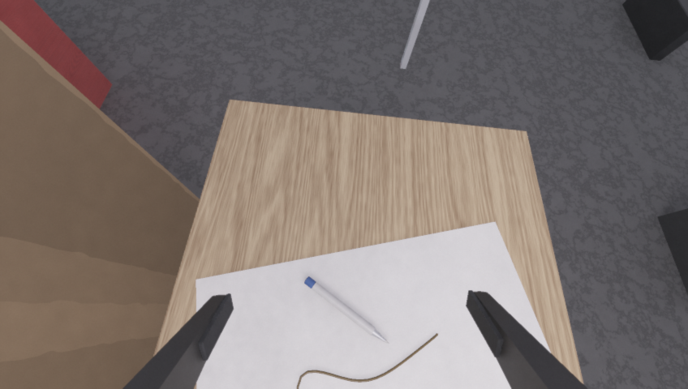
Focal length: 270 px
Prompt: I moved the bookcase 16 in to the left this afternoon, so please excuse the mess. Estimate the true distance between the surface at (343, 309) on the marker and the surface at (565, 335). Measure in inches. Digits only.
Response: 11.9

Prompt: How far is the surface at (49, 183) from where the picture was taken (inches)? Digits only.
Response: 18.3

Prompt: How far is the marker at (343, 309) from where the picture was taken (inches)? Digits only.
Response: 13.7

